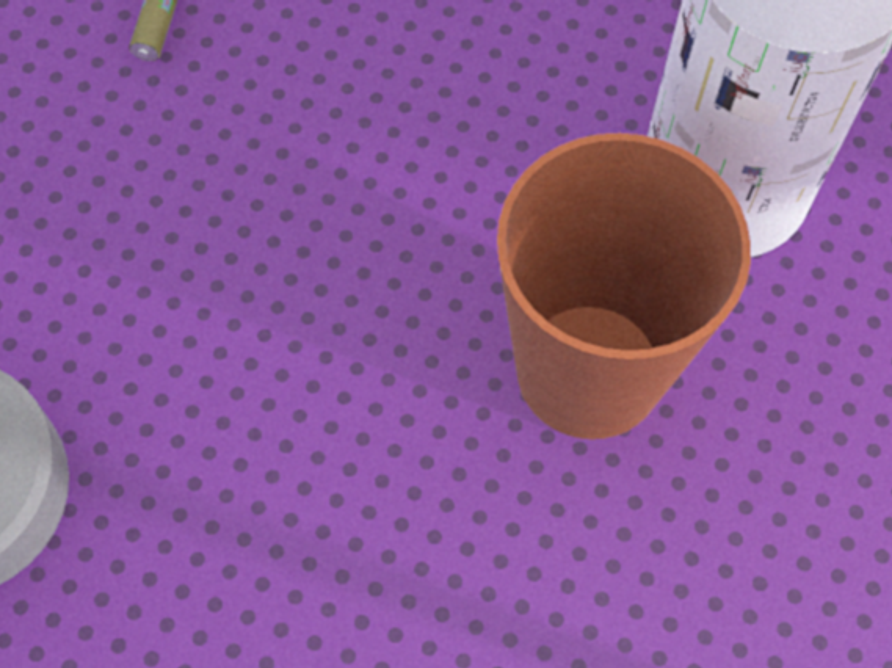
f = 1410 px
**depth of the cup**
572 mm

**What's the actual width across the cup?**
85 mm

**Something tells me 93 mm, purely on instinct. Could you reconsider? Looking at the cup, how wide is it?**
85 mm

